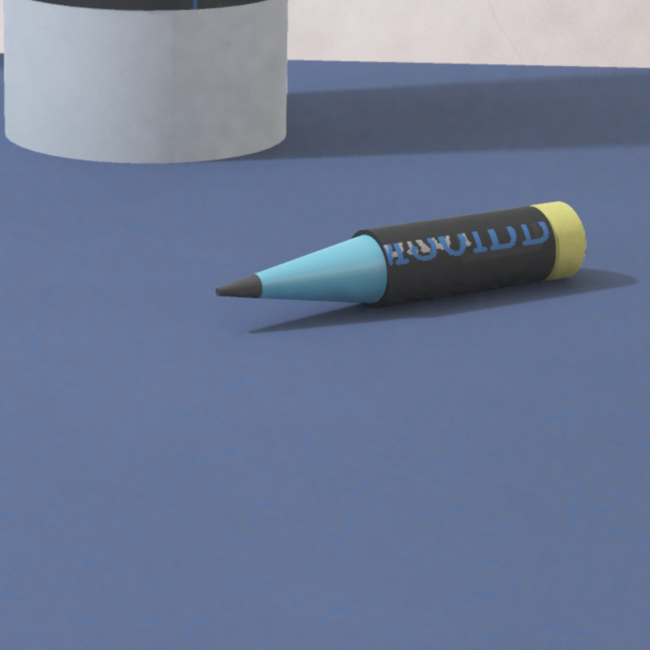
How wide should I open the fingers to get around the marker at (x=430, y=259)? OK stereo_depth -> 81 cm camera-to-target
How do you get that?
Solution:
Distance from the camera = 81.0 cm (given)
Endpoints: (394, 225), (406, 302)
Size in the image = √((406 - 394)² + (302 - 225)²) = 78 px
Focal length ≈ 2930 px
True size = distance from the camera · size in the image / focal length = 81.0 · 78 / 2930 = 2.2 cm
